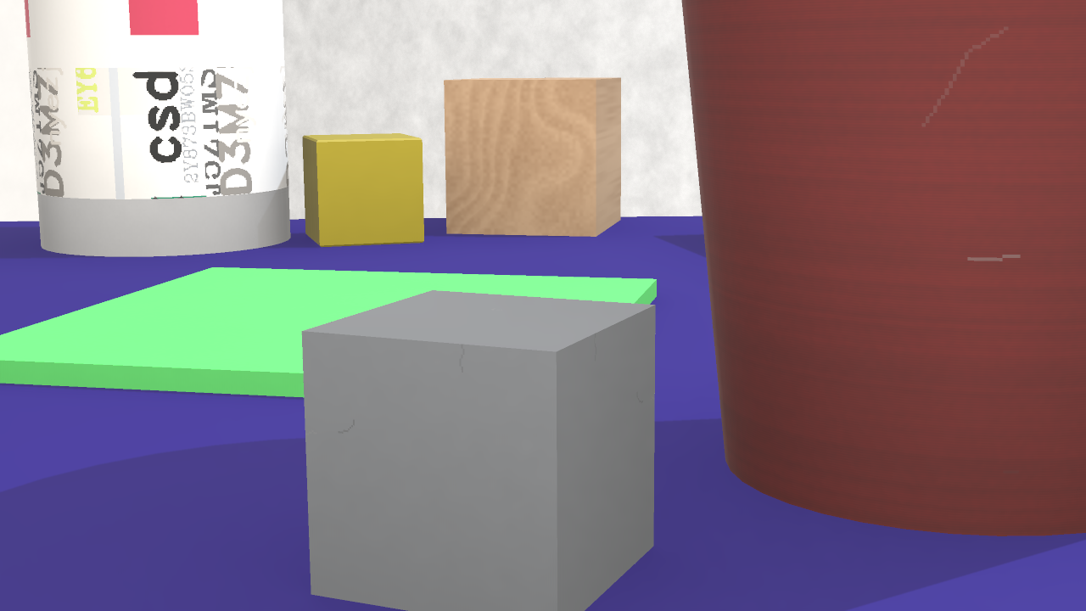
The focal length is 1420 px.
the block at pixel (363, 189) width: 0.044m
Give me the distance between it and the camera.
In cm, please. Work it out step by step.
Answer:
Physical size ≈ 4.4 cm (from the question)
Endpoints: (304, 191), (423, 188)
Size in pixels = sqrt((423 - 304)^2 + (191 - 188)^2) = 119 px
Depth = focal length * physical size / size in pixels = 1420 * 4.4 / 119 = 52.5 cm
